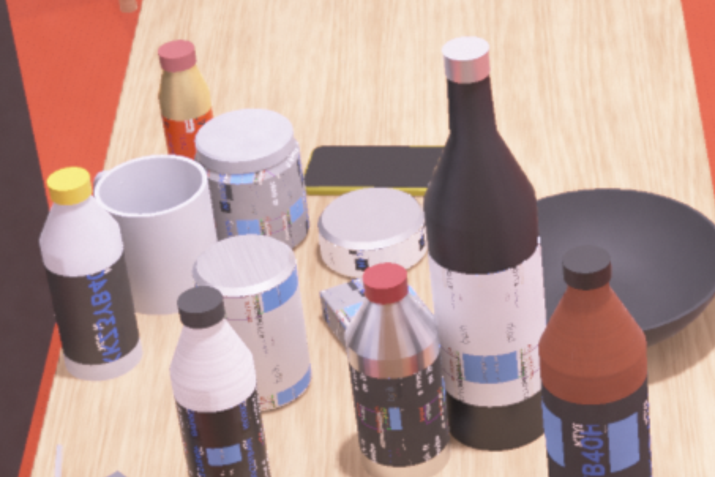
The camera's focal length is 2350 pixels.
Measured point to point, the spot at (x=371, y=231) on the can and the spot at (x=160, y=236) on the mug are 0.17 m apart.
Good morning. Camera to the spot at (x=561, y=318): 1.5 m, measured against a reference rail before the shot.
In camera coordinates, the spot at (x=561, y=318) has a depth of 1.5 m.
